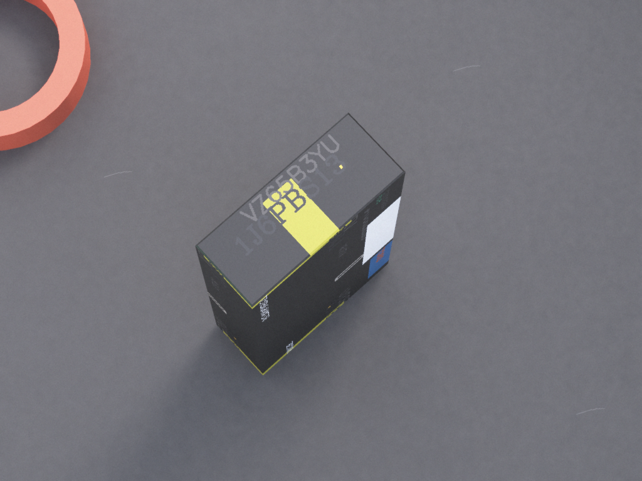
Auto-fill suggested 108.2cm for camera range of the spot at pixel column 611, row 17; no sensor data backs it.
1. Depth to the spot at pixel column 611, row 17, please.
95.7cm.
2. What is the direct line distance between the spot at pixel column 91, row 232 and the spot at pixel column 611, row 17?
30.8cm.
